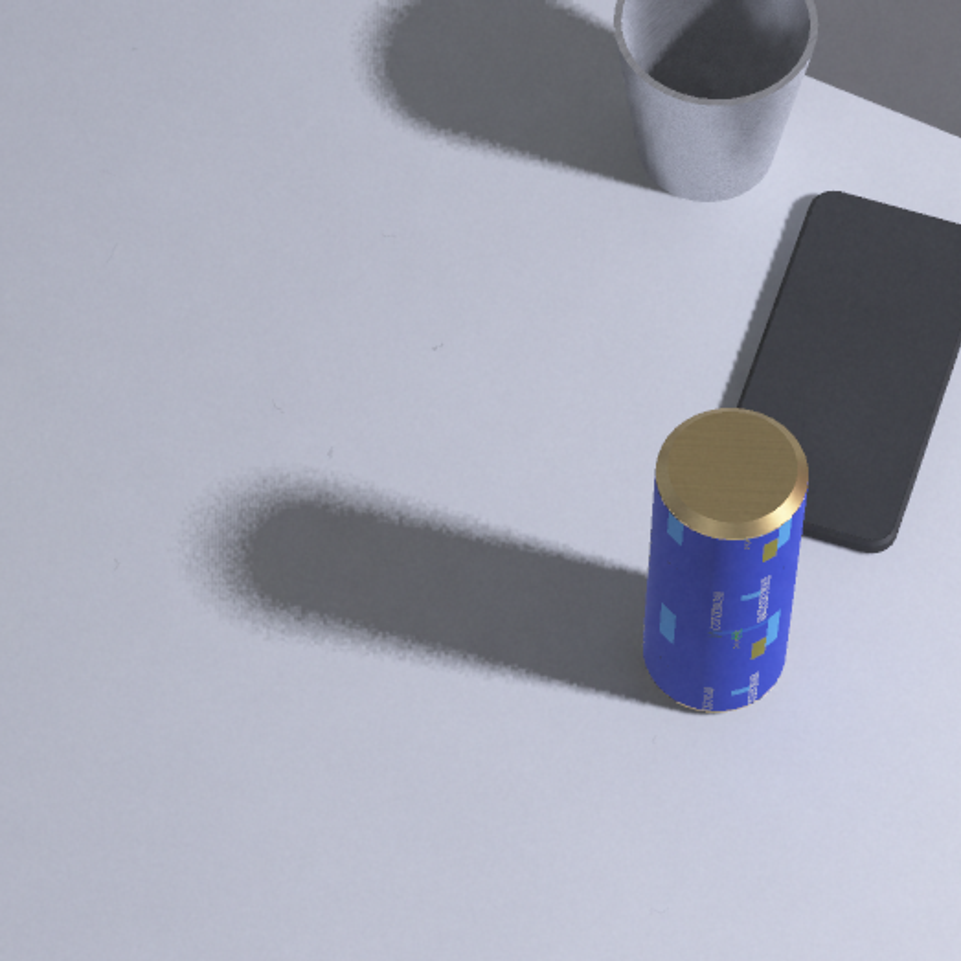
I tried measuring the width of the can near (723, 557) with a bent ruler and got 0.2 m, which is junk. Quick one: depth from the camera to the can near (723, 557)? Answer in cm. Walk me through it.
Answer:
Actual size ~ 5.2 cm
Opposite edges: (648, 550), (796, 569)
Size in the image = sqrt((796 - 648)**2 + (569 - 550)**2) = 149 px
Focal length ~ 4640 px
Distance from the camera = focal length * actual size / size in the image = 4640 * 5.2 / 149 = 161.9 cm
